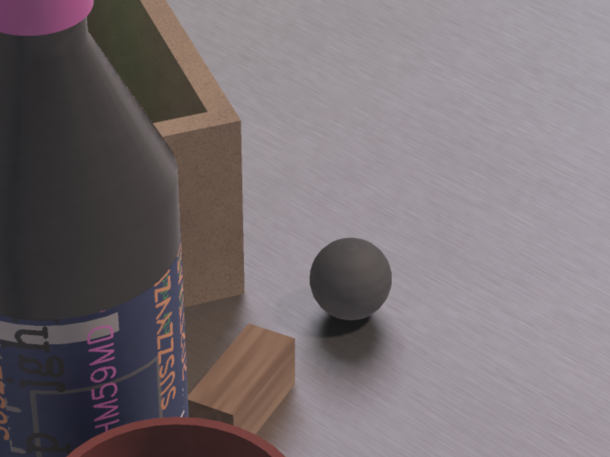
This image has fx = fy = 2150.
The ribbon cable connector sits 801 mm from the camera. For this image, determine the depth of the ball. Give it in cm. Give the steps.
Actual size ≈ 2.8 cm
Edge pixels: (309, 279), (391, 279)
Size in the image = 391 - 309 = 82 px
Distance = focal length × actual size / size in the image = 2150 × 2.8 / 82 = 73.4 cm
